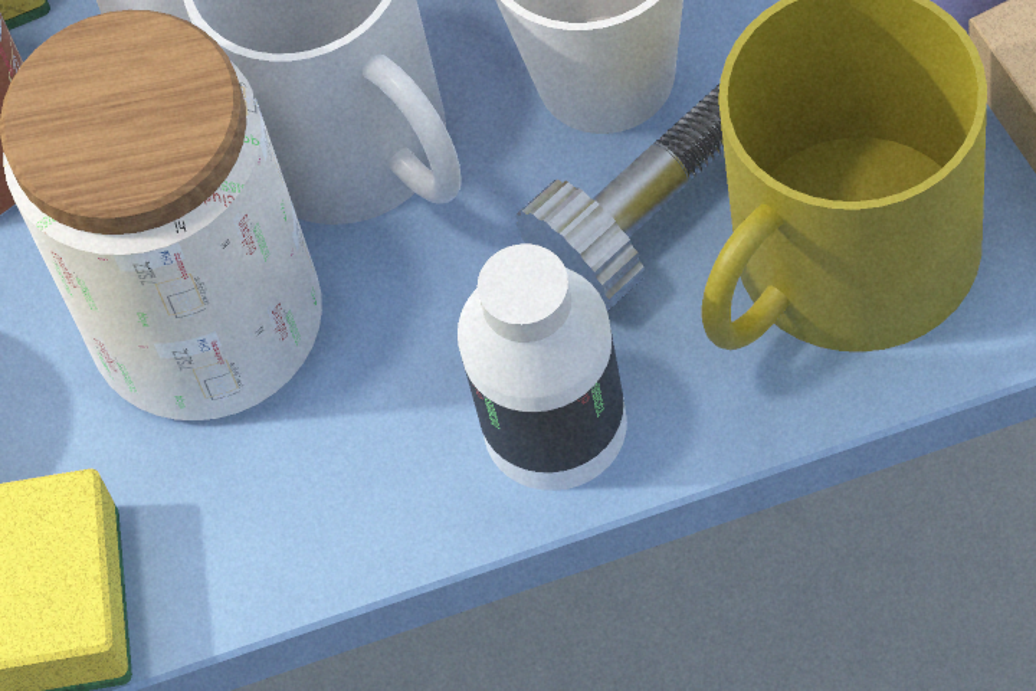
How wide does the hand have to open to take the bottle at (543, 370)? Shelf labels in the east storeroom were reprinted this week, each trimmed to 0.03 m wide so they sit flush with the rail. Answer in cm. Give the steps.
Depth: about 109.7 cm
Opposite edges: (470, 384), (613, 348)
Apparent size = sqrt((613 - 470)^2 + (384 - 348)^2) = 147 px
Focal length: about 3260 px
Real size = depth * apparent size / focal length = 109.7 * 147 / 3260 = 4.9 cm
